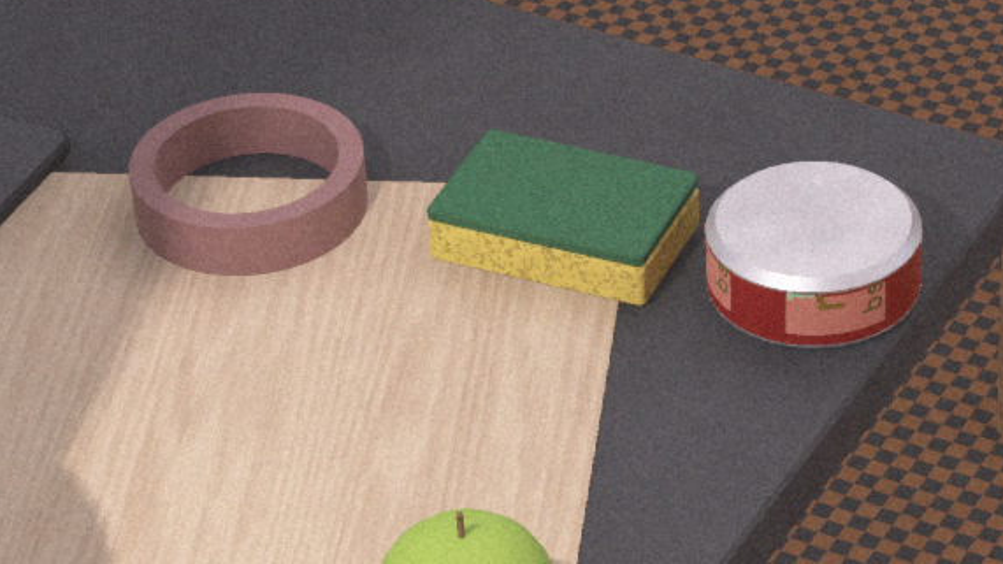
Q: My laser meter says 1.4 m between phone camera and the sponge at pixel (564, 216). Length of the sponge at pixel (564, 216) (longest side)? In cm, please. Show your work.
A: Depth = 140.0 cm (given)
Opposite edges: (442, 190), (684, 242)
Size in pixels = √((684 - 442)² + (242 - 190)²) = 248 px
Focal length ≈ 3390 px
True size = depth · size in pixels / focal length = 140.0 · 248 / 3390 = 10.2 cm
